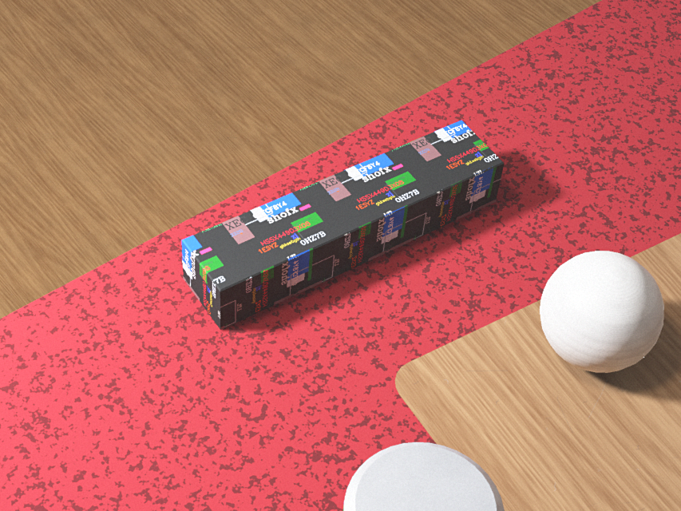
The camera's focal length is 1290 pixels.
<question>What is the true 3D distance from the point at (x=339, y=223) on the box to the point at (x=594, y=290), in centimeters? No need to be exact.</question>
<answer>15 cm</answer>
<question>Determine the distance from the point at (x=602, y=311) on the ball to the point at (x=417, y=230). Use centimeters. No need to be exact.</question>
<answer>14 cm</answer>
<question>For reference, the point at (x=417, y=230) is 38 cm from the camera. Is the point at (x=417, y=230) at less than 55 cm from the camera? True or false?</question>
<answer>true</answer>
